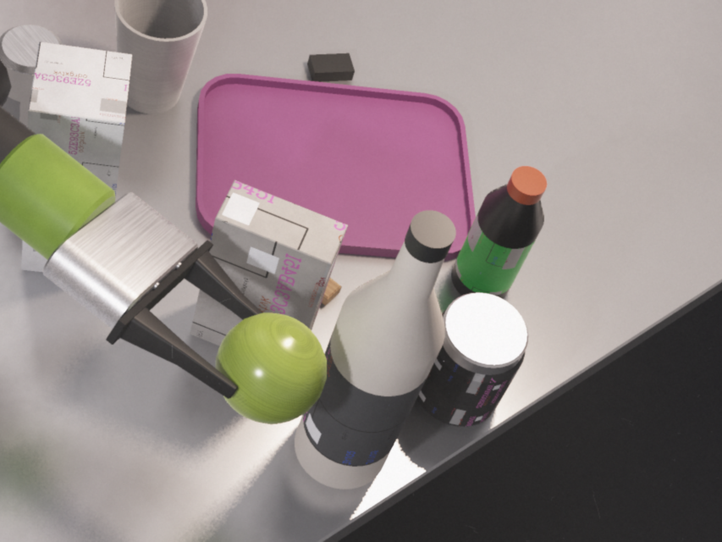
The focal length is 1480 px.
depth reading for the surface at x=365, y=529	75.4 in
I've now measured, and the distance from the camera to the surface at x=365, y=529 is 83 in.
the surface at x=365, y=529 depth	83 in
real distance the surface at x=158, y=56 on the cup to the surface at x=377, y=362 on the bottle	17.2 in
